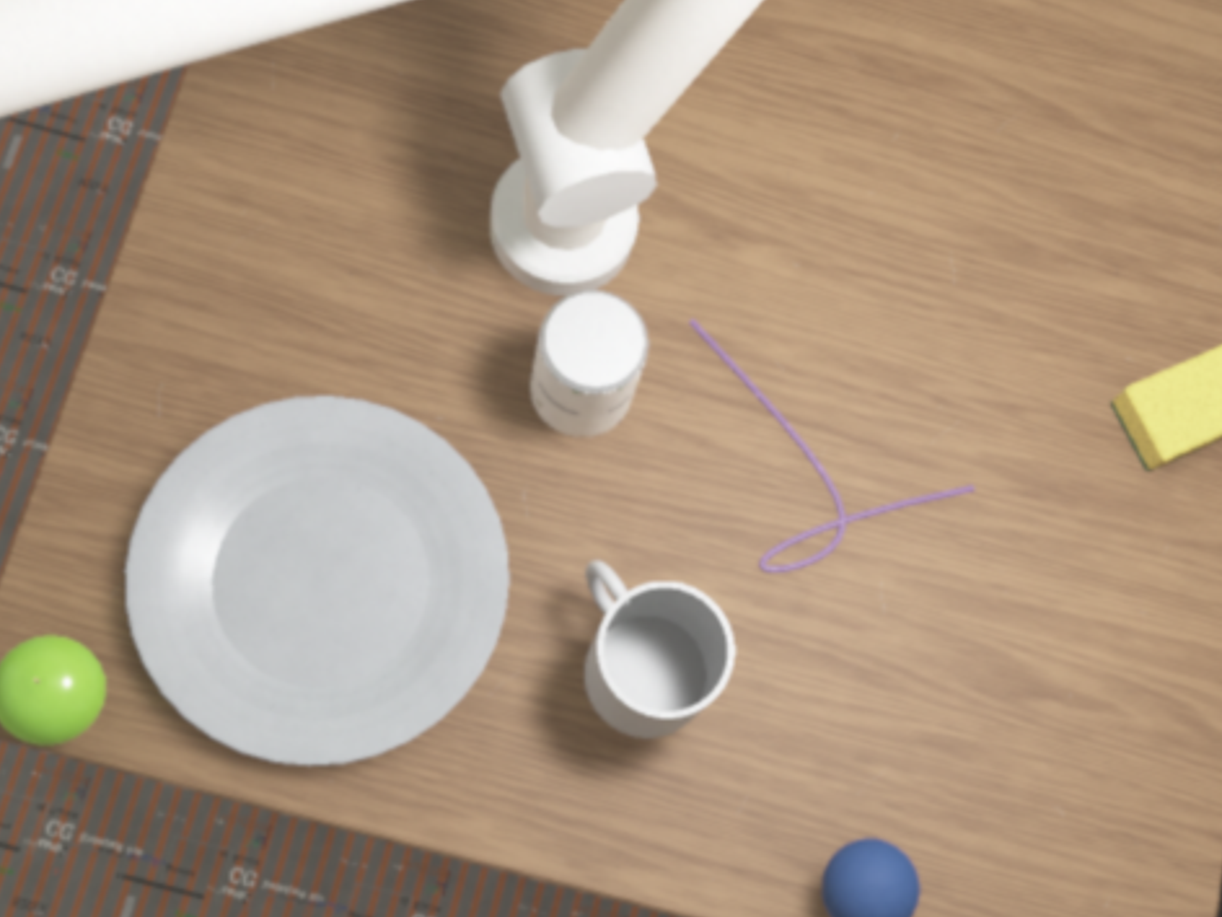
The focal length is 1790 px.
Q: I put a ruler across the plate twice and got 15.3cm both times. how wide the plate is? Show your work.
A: Real size ~ 15.3 cm (from the question)
There's nothing to calculate: the width is 15.3 cm.
